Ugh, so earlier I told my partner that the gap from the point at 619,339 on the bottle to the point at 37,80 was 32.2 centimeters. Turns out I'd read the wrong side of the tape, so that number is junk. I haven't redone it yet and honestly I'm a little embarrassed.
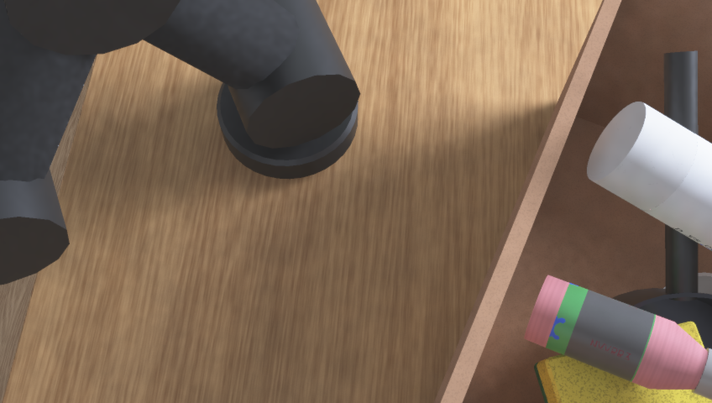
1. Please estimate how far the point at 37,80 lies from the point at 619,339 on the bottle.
Roughly 40.2 centimeters.
